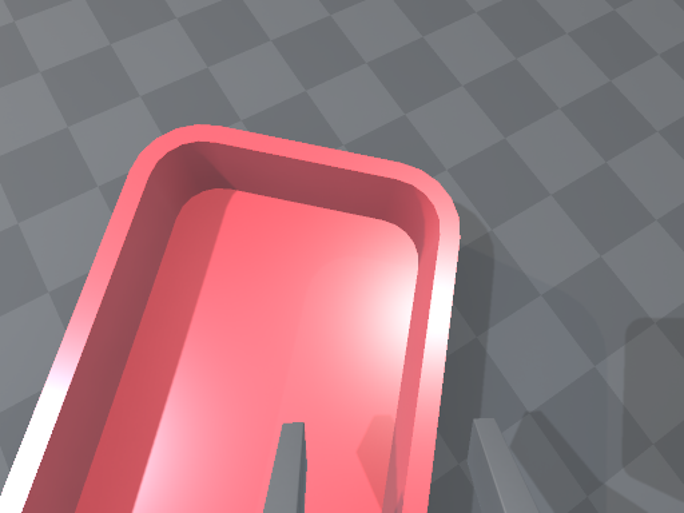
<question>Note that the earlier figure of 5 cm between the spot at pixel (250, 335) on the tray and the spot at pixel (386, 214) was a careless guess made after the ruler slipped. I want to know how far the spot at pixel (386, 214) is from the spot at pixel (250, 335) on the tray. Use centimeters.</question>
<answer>Between the spot at pixel (250, 335) on the tray and the spot at pixel (386, 214), the distance is 6 cm.</answer>
